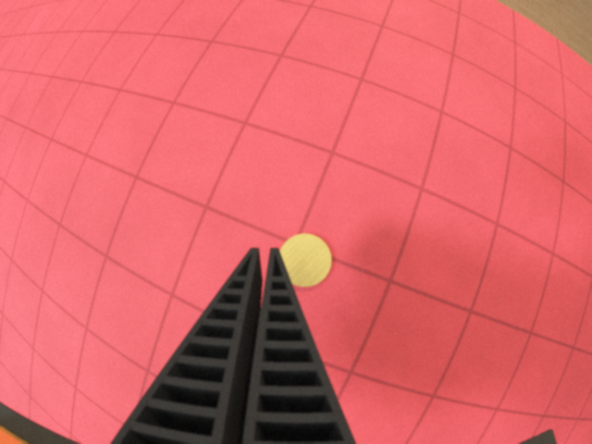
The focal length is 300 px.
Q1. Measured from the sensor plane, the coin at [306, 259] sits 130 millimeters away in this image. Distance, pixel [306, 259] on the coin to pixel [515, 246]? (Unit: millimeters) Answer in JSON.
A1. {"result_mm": 111}

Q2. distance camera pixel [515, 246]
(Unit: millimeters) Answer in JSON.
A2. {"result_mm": 126}

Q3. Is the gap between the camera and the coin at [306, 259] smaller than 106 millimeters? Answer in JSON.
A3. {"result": false}

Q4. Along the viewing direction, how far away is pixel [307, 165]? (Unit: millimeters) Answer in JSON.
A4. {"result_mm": 138}

